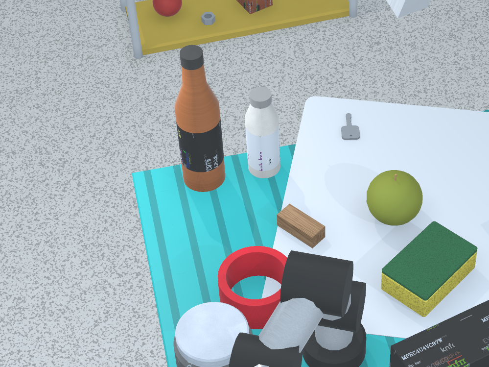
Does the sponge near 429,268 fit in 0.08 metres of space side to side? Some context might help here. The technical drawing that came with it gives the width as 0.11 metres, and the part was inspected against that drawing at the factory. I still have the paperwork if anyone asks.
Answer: No
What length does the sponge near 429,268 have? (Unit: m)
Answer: 0.16 metres
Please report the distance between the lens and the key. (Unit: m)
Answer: 2.42 metres
